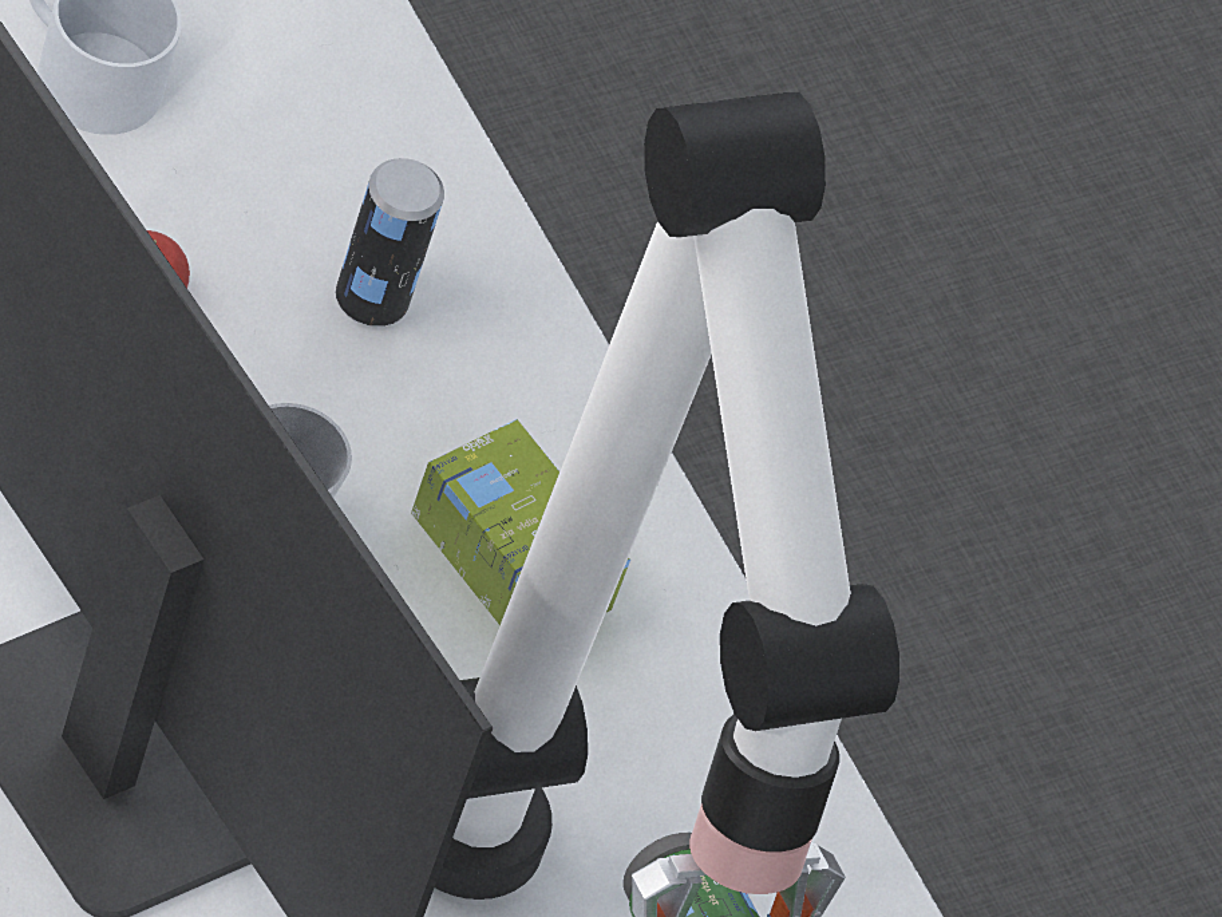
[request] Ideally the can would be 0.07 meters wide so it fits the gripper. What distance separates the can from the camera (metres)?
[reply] 5.45
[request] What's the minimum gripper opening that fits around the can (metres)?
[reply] 0.05
